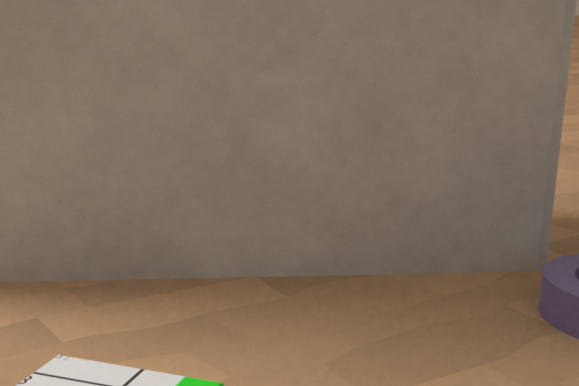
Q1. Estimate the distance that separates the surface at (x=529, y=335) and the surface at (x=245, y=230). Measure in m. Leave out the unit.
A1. 0.186

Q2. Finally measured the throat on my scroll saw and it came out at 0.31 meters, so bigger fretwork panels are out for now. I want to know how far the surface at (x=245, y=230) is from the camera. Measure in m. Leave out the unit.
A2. 0.62

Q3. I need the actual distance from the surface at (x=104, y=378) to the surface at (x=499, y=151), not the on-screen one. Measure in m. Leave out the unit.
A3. 0.334

